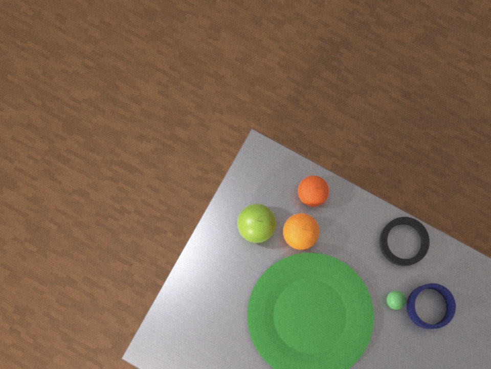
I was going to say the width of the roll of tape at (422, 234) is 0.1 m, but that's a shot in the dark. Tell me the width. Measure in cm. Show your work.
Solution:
Distance ≈ 186.5 cm
Opposite edges: (379, 241), (429, 241)
Size in pixels = 429 - 379 = 50 px
Focal length ≈ 880 px
True size = distance · size in pixels / focal length = 186.5 · 50 / 880 = 10.6 cm
